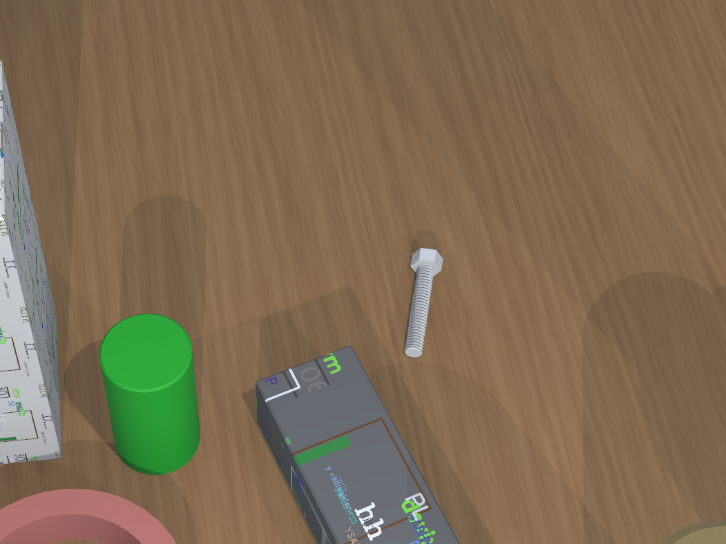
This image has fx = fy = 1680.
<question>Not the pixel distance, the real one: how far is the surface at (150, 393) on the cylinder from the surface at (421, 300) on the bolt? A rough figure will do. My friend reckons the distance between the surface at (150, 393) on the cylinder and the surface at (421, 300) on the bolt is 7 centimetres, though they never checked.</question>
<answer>I'd say 15 centimetres.</answer>
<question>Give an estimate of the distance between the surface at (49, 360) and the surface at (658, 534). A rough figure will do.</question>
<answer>roughly 27 centimetres</answer>
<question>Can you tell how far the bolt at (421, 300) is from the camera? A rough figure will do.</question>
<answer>I'd say 76 centimetres.</answer>
